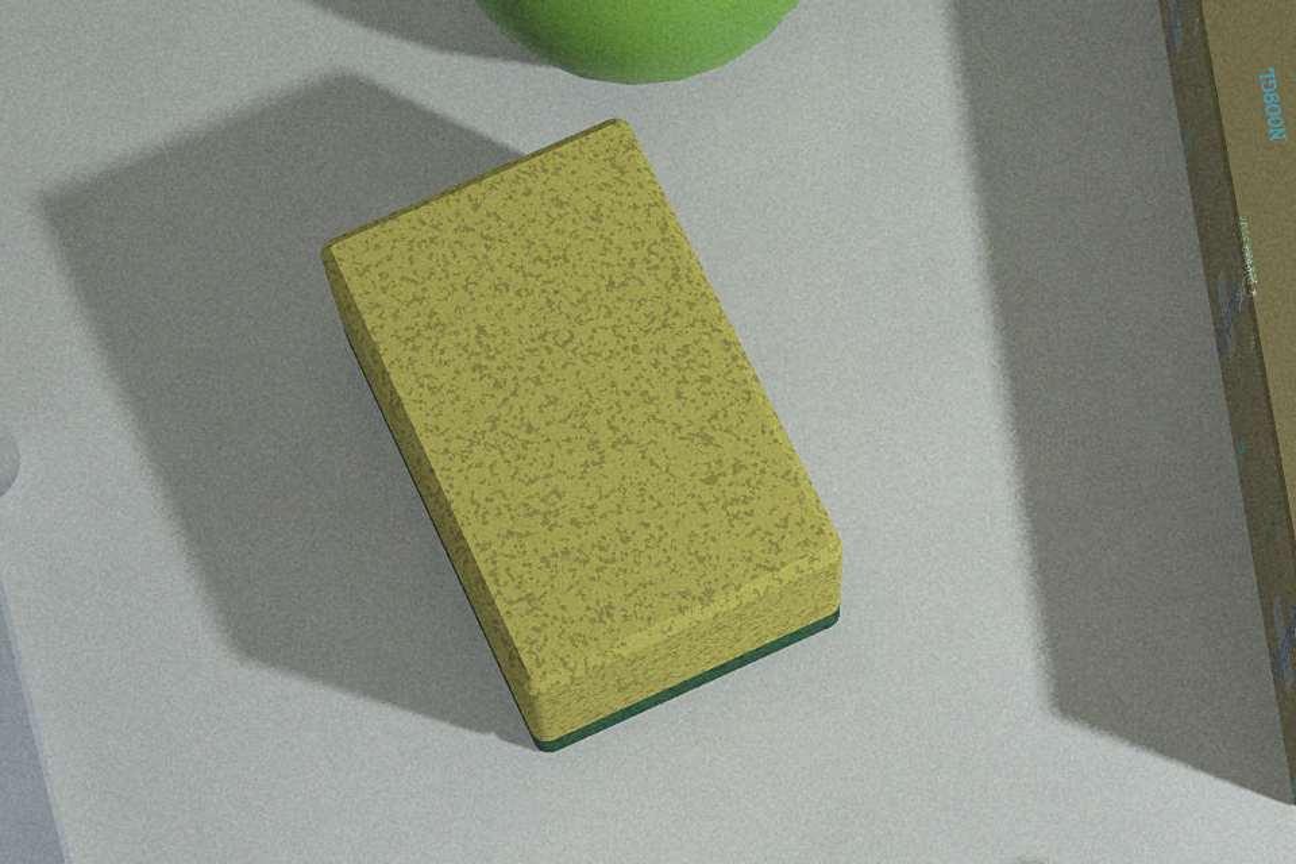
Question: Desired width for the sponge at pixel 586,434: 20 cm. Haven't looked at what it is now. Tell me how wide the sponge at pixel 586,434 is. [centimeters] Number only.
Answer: 5.7

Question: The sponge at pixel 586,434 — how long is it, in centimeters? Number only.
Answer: 9.1

